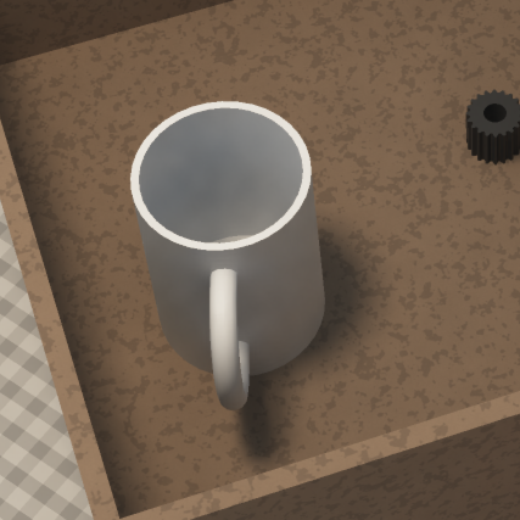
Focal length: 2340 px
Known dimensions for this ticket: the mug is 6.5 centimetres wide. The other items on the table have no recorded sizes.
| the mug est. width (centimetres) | 6.5 |
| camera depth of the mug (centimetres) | 94 |
